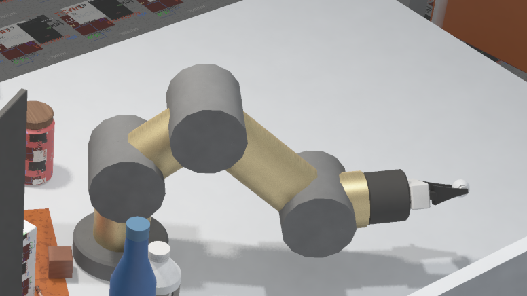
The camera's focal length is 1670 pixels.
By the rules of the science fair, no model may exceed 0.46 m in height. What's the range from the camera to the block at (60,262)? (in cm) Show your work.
True size ≈ 3.6 cm
Endpoints: (47, 262), (73, 262)
Size in pixels = 73 − 47 = 26 px
Depth = focal length × true size / size in pixels = 1670 × 3.6 / 26 = 231.2 cm
